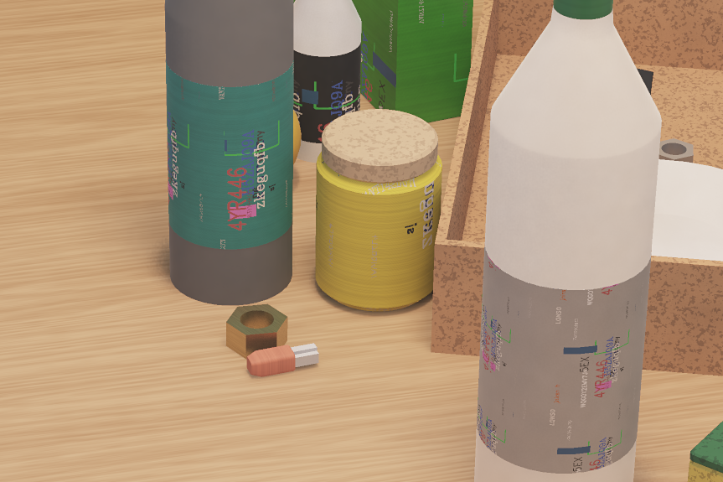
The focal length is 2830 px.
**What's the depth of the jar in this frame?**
5.5 feet

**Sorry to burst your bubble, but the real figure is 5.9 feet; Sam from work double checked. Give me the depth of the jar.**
5.9 feet

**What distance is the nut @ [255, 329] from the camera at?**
5.9 feet

